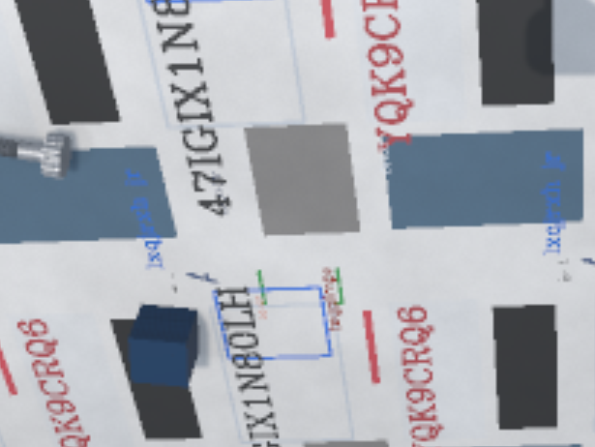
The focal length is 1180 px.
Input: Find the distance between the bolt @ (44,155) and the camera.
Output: 52.5 centimetres.
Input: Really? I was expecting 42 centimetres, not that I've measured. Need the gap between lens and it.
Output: 52.5 centimetres.
